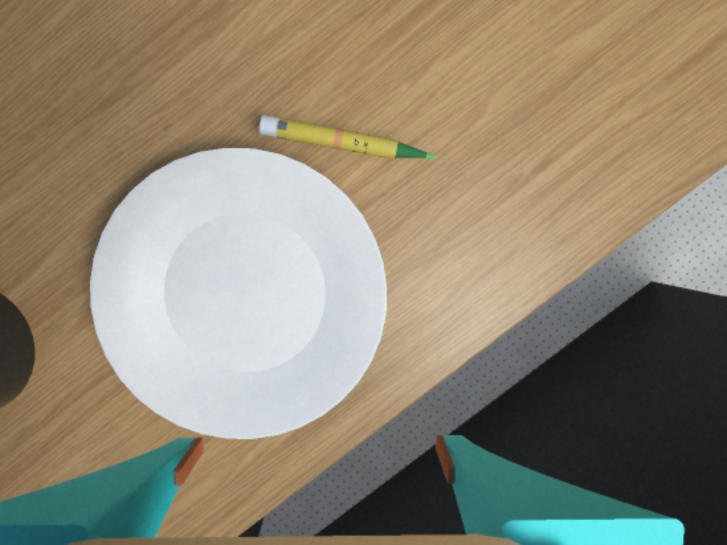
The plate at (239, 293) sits 0.377 m from the camera.
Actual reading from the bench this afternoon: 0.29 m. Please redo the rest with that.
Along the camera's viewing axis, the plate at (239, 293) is 0.29 m out.
